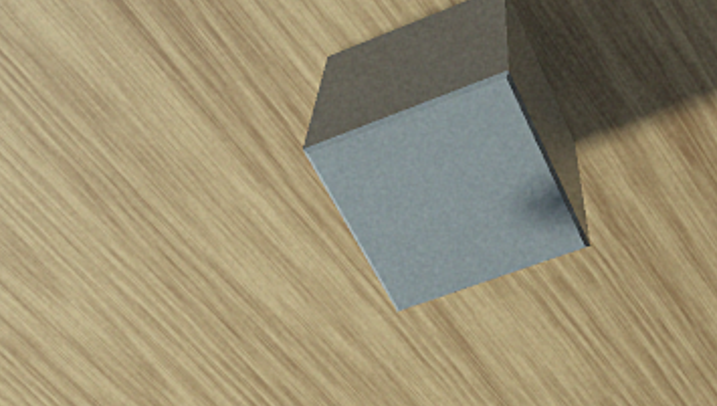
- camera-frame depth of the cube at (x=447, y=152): 15 cm
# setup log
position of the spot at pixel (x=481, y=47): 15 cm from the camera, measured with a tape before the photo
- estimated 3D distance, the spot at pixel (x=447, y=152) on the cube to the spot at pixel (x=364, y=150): 1 cm
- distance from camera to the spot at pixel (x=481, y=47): 15 cm
